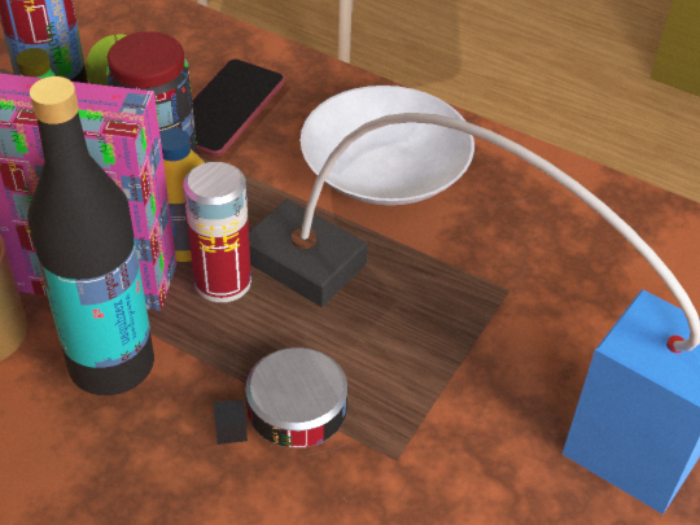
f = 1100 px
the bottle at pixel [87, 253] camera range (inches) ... 32
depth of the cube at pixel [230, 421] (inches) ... 35.3
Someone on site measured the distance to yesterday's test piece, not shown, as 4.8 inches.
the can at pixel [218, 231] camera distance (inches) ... 37
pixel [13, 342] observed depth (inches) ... 38
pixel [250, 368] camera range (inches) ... 38
